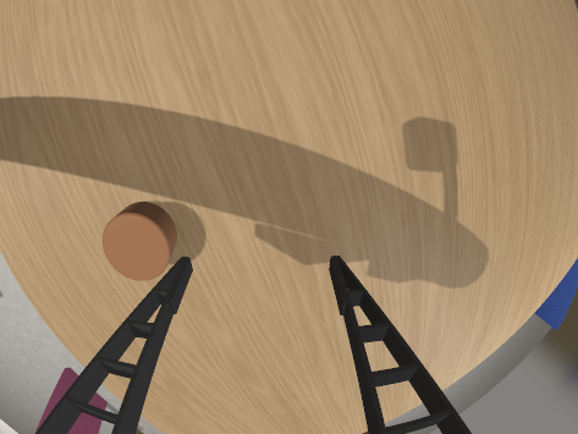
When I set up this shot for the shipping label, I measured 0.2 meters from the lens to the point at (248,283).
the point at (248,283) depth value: 0.2 meters.
